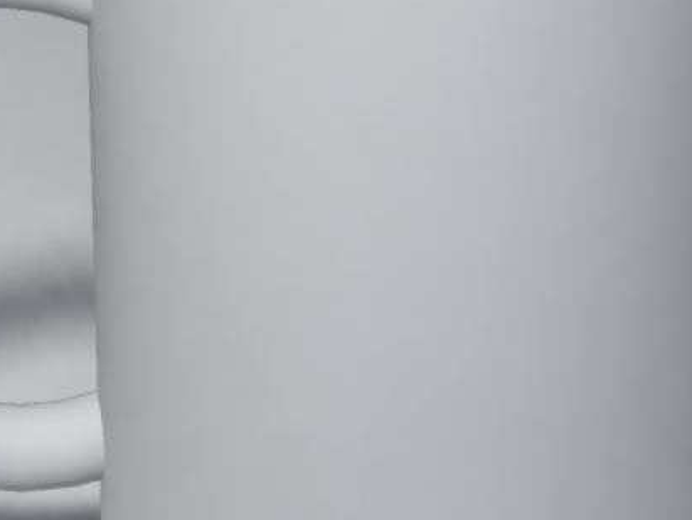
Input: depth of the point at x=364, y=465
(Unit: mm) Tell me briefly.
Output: Roughly 523 mm.
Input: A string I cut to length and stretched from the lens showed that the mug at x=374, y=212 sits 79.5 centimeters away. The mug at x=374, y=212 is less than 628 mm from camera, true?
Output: No.
